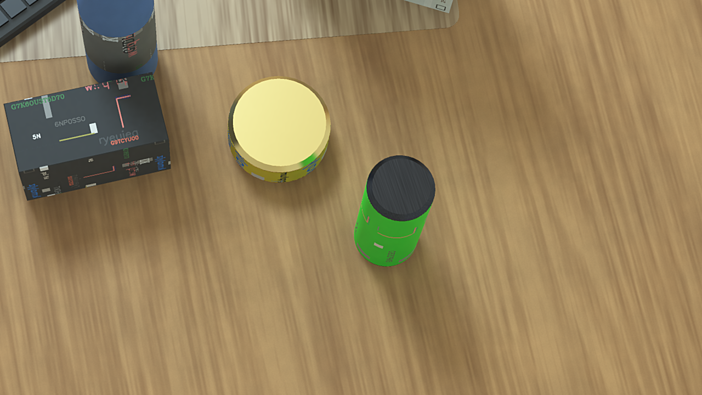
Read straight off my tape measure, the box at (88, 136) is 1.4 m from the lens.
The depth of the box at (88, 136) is 1.4 m.
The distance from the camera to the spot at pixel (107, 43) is 1.39 m.
